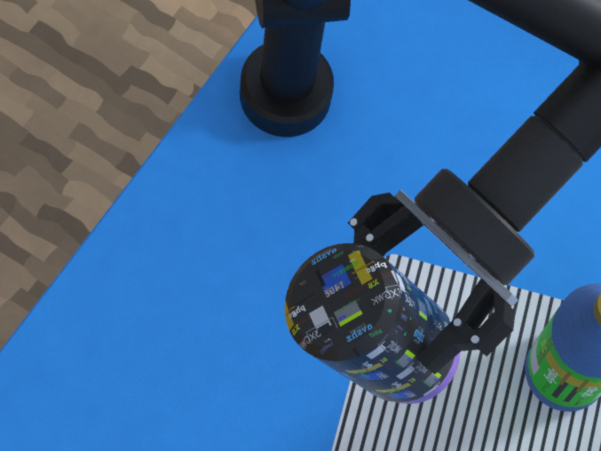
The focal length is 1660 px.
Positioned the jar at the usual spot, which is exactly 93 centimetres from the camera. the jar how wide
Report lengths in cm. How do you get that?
Depth ≈ 93.0 cm, as given
Endpoints: (339, 372), (408, 279)
Size in pixels = √((408 − 339)² + (372 − 279)²) = 116 px
Real size = depth × size in pixels / focal length = 93.0 × 116 / 1660 = 6.5 cm
